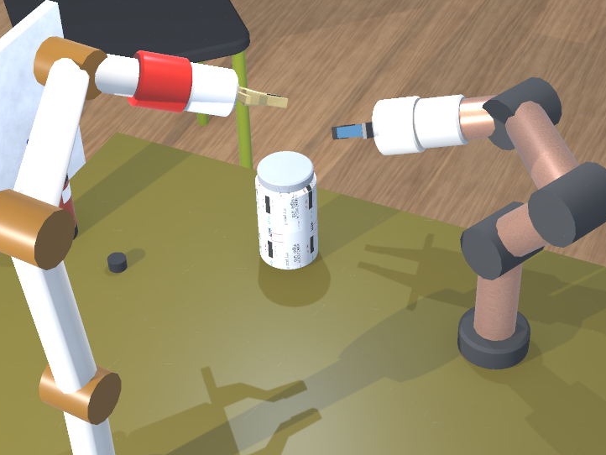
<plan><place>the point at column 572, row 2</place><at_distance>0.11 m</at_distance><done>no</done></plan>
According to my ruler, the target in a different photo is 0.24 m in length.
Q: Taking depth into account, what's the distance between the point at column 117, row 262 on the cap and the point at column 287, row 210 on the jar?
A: Roughly 0.25 m.
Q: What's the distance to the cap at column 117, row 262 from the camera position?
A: Roughly 1.71 m.
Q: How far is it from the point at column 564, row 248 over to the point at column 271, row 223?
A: Roughly 1.23 m.
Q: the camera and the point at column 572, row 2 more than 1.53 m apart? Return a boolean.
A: True
